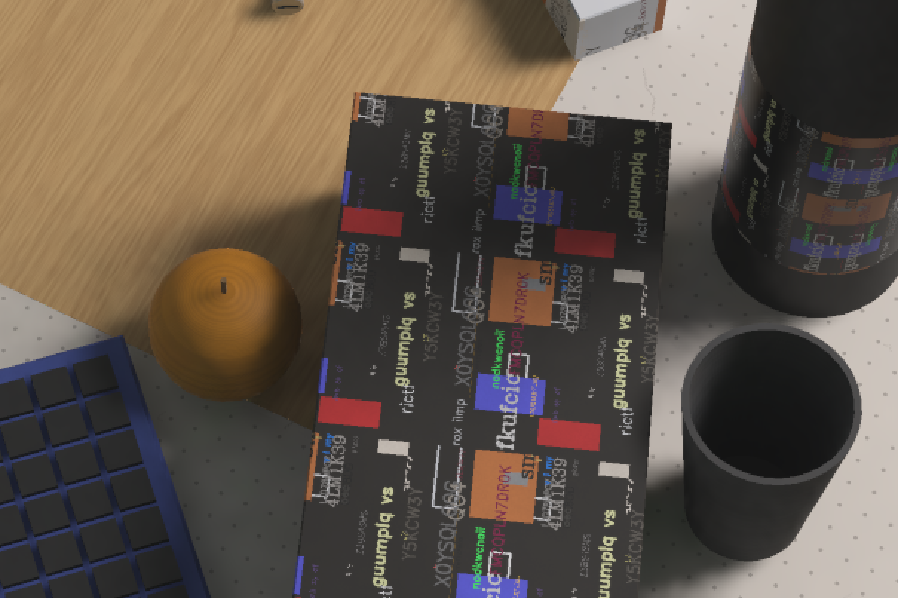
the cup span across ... 0.07 m
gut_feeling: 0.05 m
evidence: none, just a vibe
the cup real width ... 0.07 m
